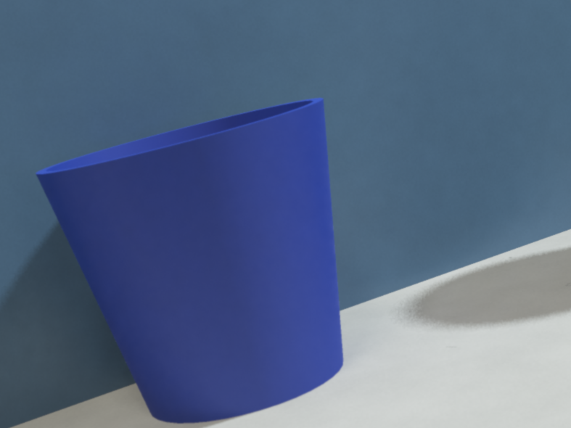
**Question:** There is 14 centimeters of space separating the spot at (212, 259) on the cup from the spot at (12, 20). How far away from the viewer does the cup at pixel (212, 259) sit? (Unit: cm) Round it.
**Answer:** roughly 37 centimeters

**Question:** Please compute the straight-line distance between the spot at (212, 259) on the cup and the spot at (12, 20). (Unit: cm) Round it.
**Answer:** 14 centimeters

